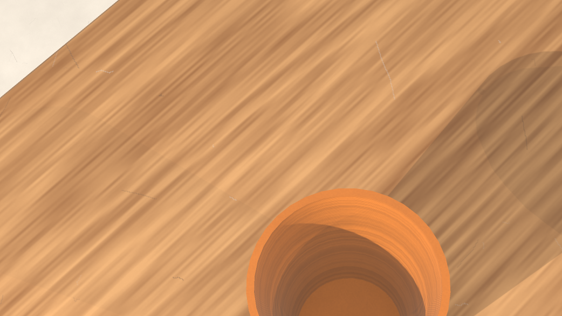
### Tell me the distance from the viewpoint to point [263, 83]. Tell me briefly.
Maybe 500 mm.

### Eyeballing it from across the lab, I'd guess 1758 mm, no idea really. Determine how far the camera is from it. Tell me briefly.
Depth: 500 mm.

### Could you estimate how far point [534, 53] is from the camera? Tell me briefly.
About 495 mm.

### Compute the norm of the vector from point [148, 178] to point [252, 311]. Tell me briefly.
Somewhere around 136 mm.

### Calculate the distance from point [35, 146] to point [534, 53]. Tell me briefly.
Straight line: 255 mm.

